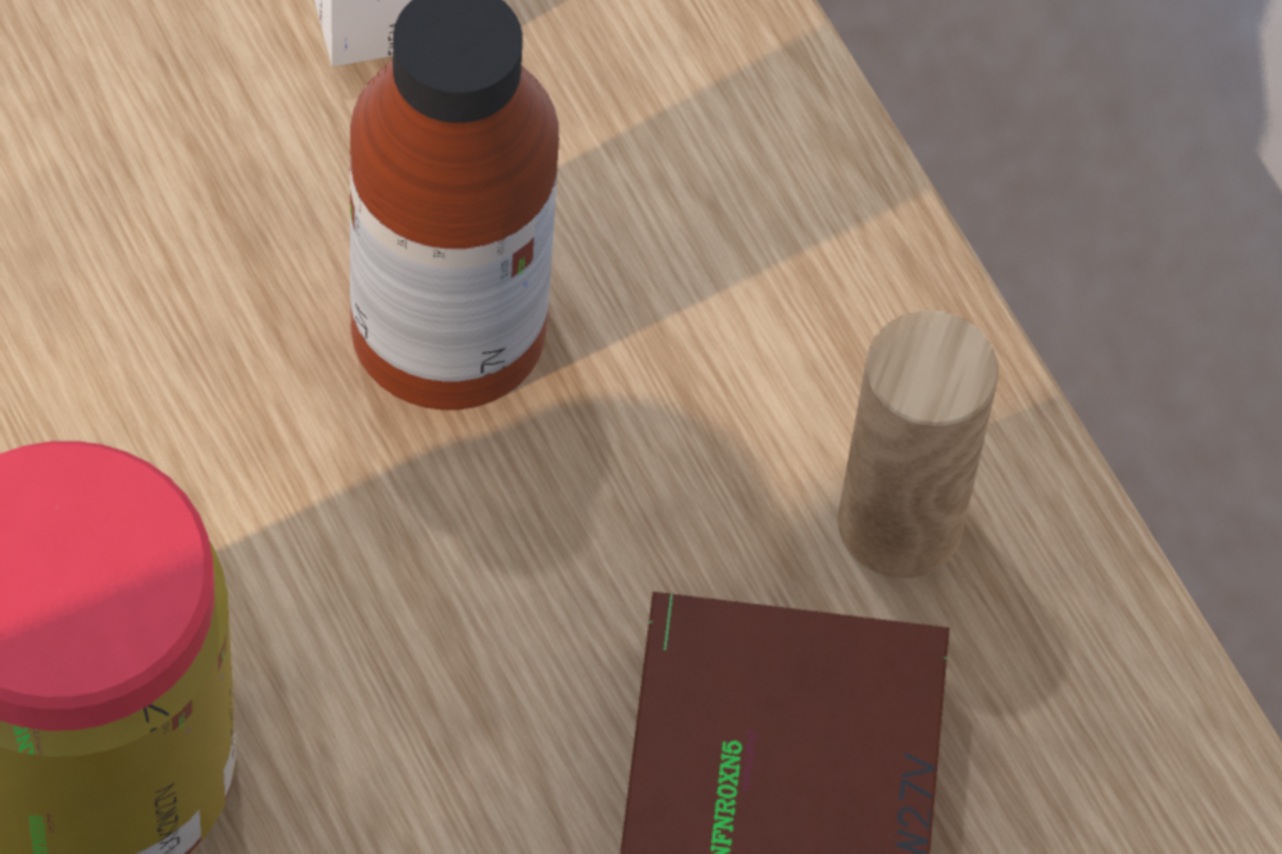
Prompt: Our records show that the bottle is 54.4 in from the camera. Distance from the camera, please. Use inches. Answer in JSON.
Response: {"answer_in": 54.4}

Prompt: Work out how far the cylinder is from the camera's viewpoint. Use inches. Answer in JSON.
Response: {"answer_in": 54.6}

